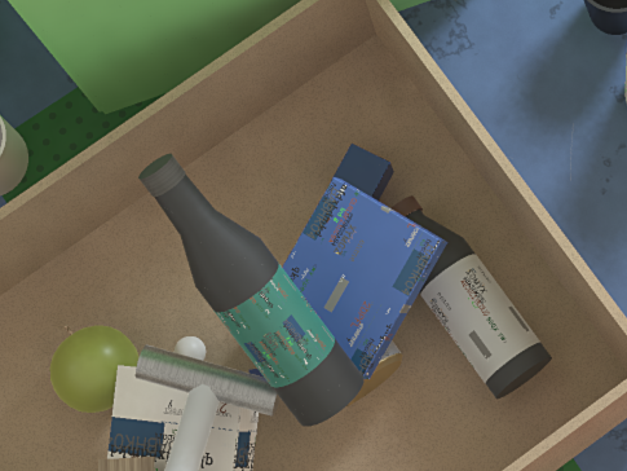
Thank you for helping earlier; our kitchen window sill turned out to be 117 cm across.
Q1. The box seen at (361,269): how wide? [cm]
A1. Approximately 10 cm.

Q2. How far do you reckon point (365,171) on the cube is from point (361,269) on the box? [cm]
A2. Approximately 12 cm.

